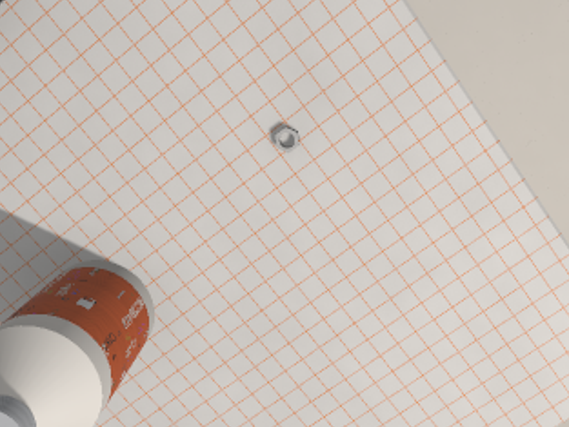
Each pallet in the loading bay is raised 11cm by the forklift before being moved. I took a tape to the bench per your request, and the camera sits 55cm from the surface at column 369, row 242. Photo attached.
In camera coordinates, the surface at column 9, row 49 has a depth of 53.8cm.
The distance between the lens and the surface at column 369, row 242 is 55cm.
